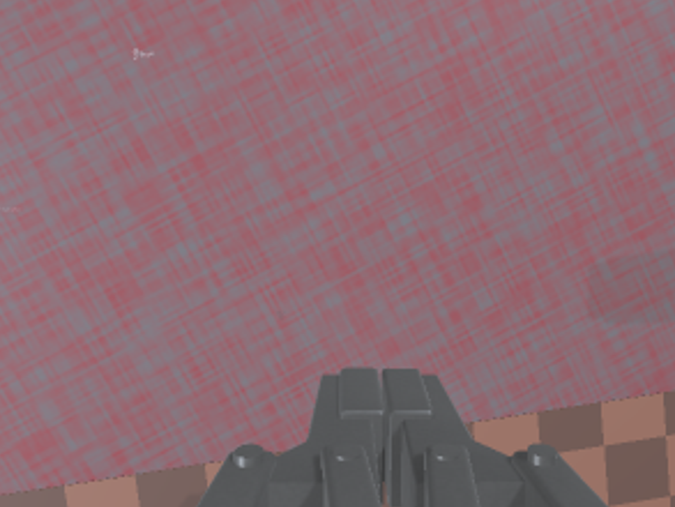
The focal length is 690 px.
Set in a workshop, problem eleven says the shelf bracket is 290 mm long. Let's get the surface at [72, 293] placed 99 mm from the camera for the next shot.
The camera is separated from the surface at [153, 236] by 201 mm.
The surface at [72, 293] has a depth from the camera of 203 mm.
